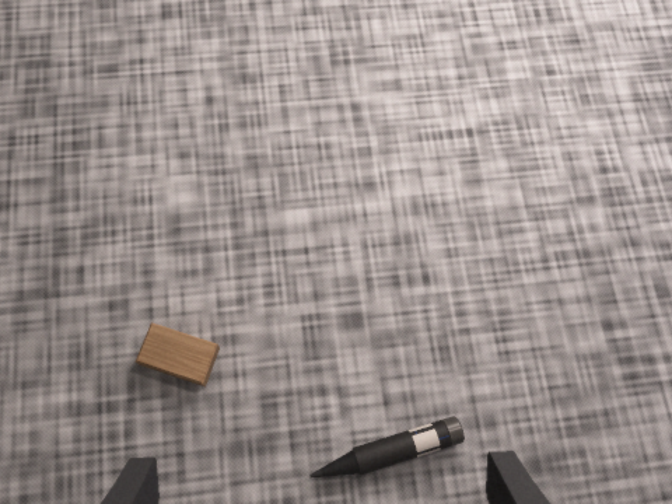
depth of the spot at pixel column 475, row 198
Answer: 48.6 cm
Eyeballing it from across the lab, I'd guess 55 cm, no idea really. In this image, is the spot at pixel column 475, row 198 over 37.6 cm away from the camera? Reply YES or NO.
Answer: YES
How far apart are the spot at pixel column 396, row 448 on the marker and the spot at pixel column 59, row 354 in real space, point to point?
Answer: 23.6 cm
